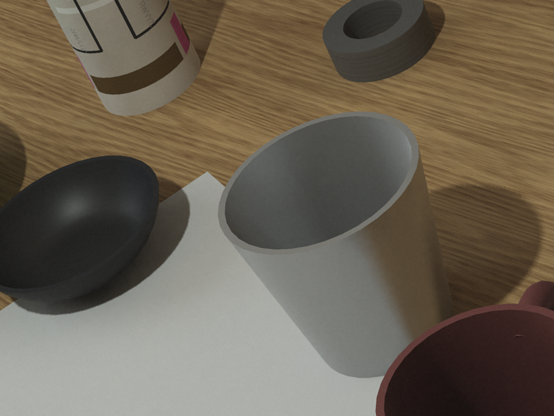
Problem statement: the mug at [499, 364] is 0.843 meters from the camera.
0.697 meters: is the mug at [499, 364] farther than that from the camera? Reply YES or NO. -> YES
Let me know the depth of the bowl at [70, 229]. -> 1.198 meters.
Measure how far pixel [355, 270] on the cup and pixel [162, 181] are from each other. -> I get 0.313 meters.
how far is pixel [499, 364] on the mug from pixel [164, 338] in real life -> Straight line: 0.294 meters.
